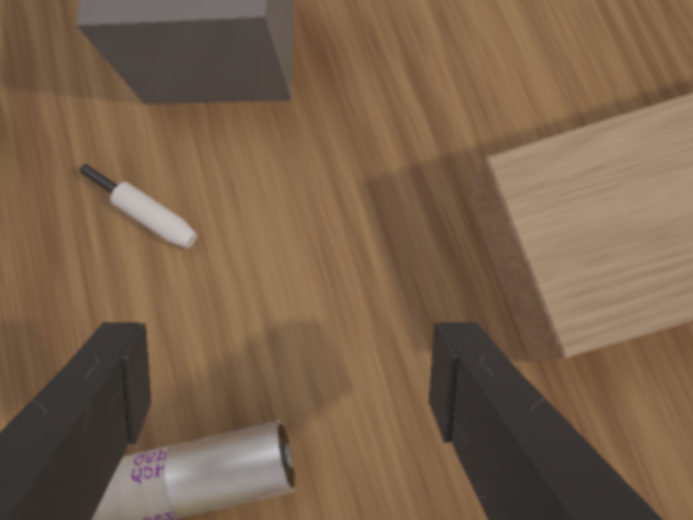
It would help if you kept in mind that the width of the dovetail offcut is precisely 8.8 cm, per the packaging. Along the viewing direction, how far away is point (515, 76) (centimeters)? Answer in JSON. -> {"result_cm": 22}
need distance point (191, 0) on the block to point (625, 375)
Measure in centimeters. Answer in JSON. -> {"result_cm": 17.3}
